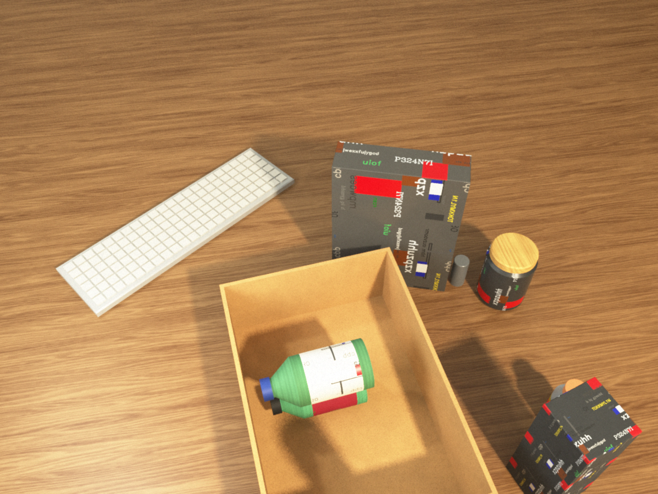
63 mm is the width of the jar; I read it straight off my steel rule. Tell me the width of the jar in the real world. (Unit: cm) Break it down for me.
Real size ≈ 6.3 cm (as stated)
Answer: 6.3 cm
